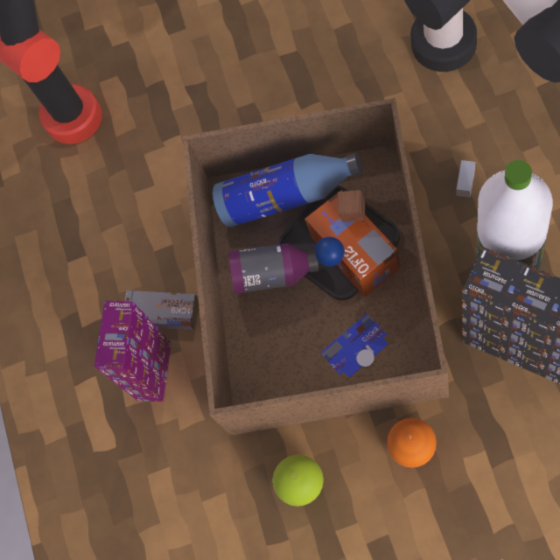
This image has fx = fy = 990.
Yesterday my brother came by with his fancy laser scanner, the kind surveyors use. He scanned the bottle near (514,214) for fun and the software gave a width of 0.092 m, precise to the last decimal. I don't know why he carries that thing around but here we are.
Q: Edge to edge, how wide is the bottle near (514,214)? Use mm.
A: 92 millimetres
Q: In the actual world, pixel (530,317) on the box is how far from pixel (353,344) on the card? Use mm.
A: 334 millimetres
